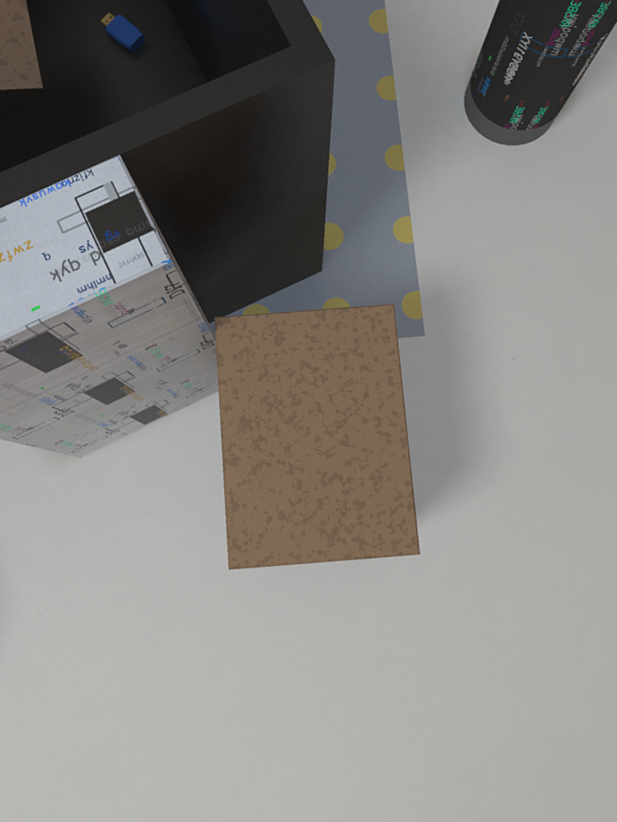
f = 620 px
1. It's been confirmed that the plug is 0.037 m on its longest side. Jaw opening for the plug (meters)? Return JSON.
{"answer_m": 0.018}
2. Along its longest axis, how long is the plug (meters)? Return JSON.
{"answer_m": 0.037}
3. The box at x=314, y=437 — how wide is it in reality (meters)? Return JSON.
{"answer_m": 0.096}
